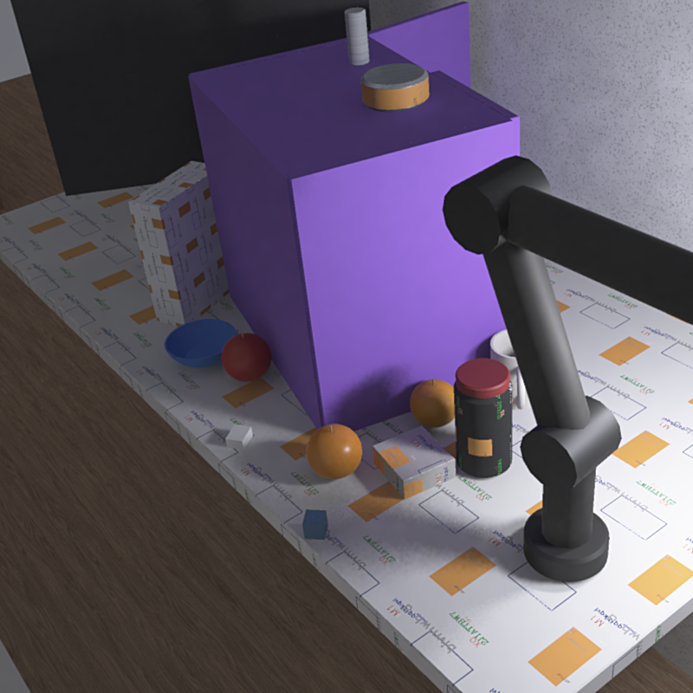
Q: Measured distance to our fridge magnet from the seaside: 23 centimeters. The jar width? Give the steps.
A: Depth ≈ 114.3 cm
Edges: (455, 417), (511, 417)
Span in the image = 511 - 455 = 56 px
Focal length ≈ 970 px
True span = depth * span in the image / focal length = 114.3 * 56 / 970 = 6.6 cm
